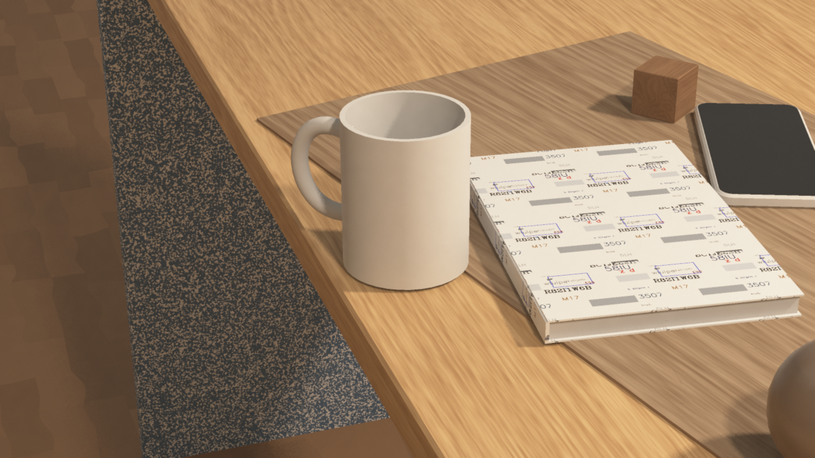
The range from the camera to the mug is 82.1 cm.
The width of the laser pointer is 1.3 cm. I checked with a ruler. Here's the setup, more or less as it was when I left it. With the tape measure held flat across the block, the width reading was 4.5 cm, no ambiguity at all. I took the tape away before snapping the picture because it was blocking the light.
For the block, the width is 4.5 cm.
